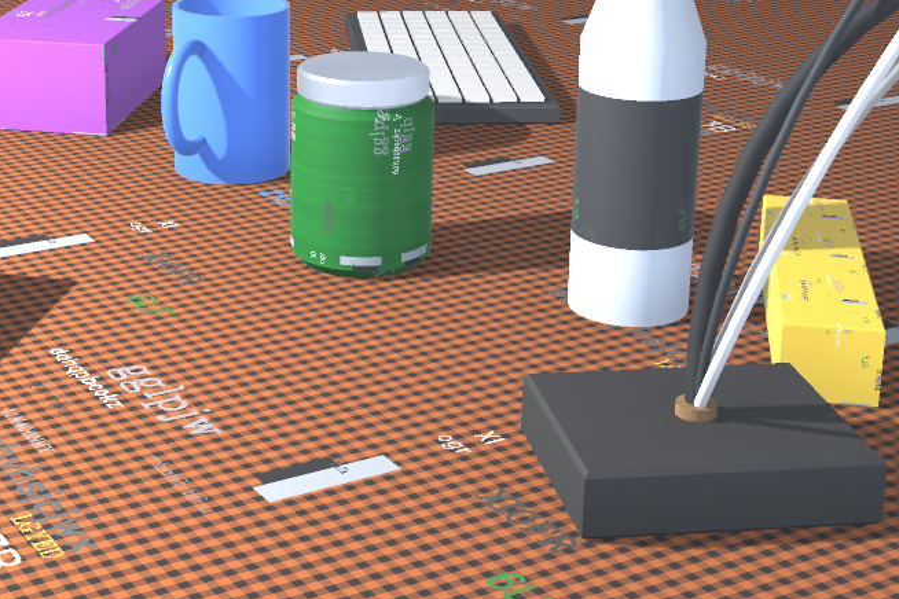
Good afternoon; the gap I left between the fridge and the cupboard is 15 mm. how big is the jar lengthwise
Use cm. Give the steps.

Distance from the camera ≈ 95.4 cm
Endpoints: (362, 51), (362, 276)
Apparent size = 276 - 51 = 225 px
Focal length ≈ 1810 px
Physical size = distance from the camera × apparent size / focal length = 95.4 × 225 / 1810 = 11.9 cm
